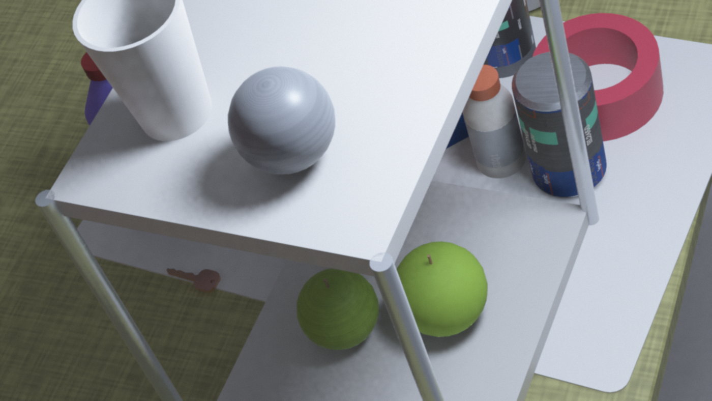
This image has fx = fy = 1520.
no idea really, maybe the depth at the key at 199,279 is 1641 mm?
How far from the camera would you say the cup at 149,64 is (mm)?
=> 932 mm.
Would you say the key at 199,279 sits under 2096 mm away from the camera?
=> Yes.
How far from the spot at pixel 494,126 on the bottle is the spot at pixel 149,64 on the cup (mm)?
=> 440 mm.
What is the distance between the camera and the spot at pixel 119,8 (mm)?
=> 974 mm.
